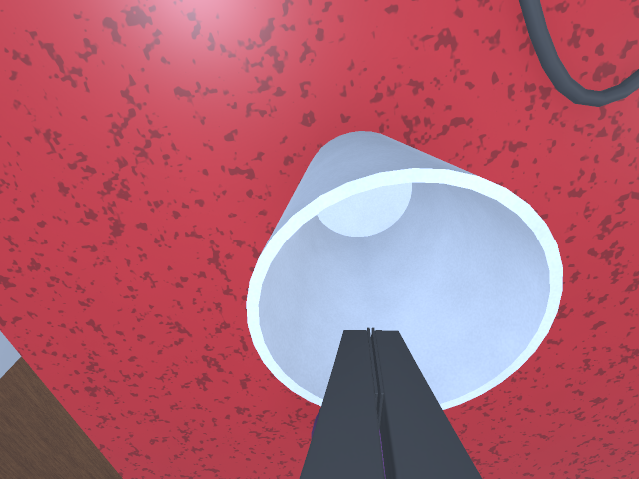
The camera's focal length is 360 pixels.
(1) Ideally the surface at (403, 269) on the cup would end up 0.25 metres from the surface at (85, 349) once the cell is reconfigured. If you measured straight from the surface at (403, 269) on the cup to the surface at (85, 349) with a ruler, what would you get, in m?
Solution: 0.2 metres
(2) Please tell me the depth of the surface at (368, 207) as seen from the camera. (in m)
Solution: 0.18 metres
